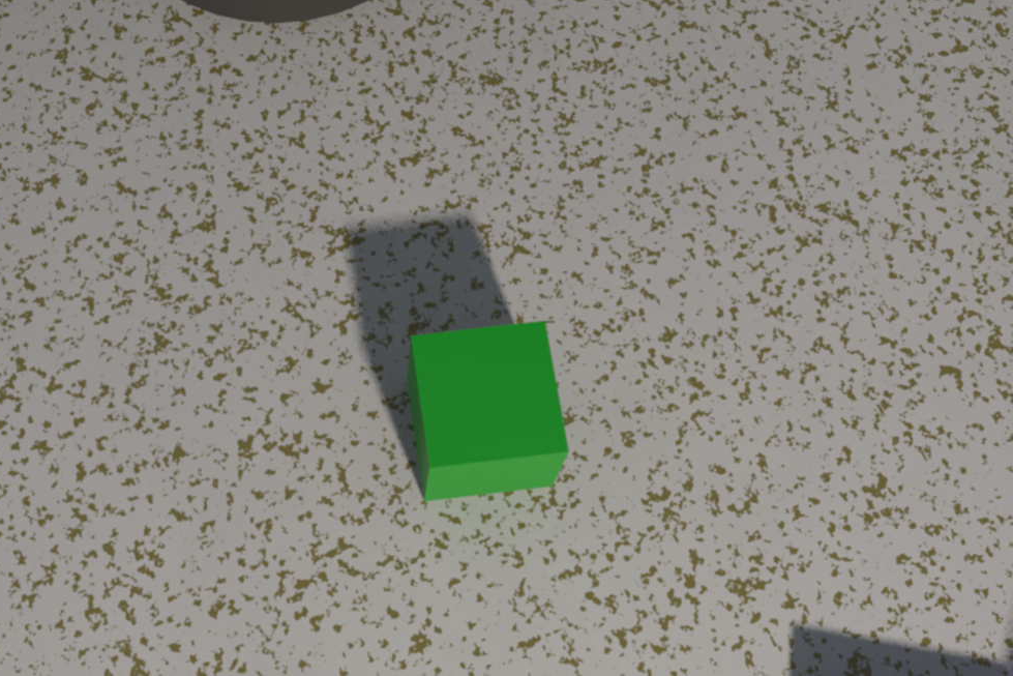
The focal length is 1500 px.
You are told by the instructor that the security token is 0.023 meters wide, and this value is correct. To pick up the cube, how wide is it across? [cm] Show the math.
Distance from the camera ≈ 34.8 cm
Edges: (413, 419), (559, 401)
Span in the image = sqrt((559 - 413)^2 + (419 - 401)^2) = 147 px
Real span = distance from the camera * span in the image / focal length = 34.8 * 147 / 1500 = 3.4 cm
